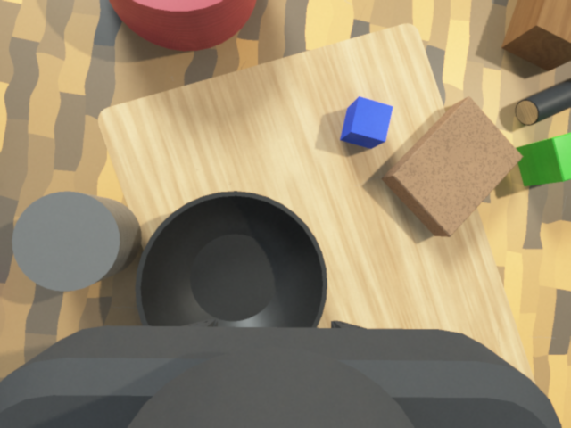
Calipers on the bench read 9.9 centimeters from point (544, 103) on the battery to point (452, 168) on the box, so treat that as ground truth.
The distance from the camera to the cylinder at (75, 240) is 21.2 centimeters.
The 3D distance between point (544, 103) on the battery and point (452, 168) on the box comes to 9.9 centimeters.
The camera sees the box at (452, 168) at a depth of 28 centimeters.
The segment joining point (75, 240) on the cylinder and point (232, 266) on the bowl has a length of 10.6 centimeters.
